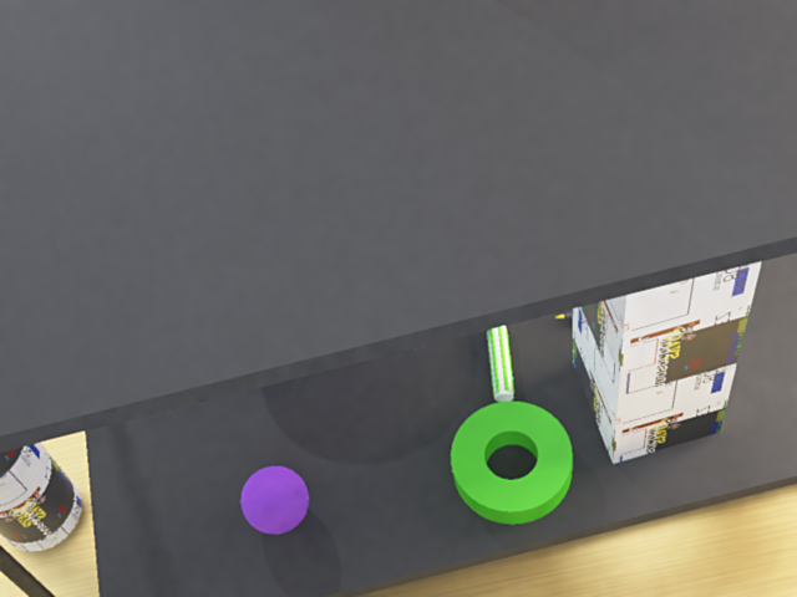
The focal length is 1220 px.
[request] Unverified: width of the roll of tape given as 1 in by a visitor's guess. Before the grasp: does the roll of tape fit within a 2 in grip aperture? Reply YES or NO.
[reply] NO
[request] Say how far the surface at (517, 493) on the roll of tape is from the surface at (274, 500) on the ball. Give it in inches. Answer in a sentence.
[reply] Measured point to point, the surface at (517, 493) on the roll of tape and the surface at (274, 500) on the ball are 6 in apart.
